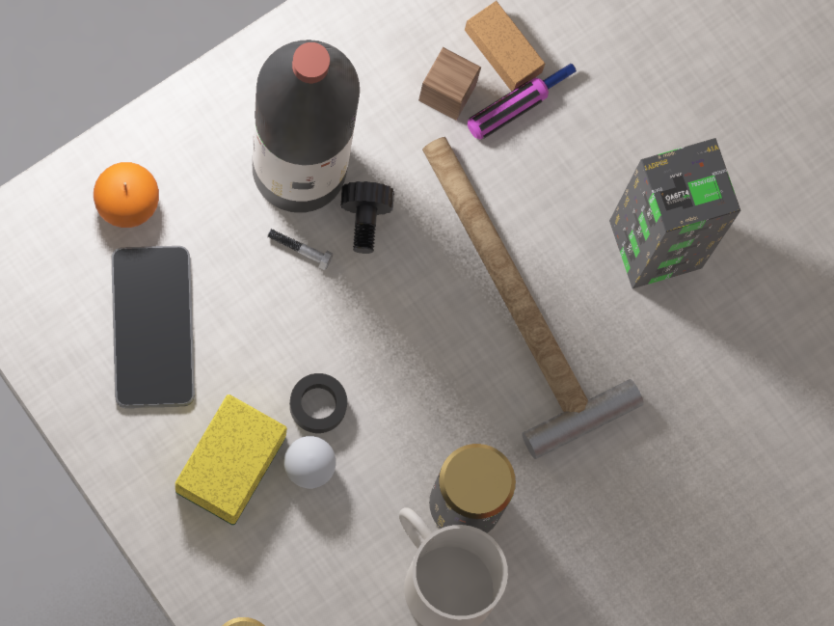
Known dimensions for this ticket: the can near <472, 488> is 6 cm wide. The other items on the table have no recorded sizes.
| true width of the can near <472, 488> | 6 cm |
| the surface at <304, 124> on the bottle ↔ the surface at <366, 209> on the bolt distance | 21 cm |
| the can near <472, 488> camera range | 233 cm |
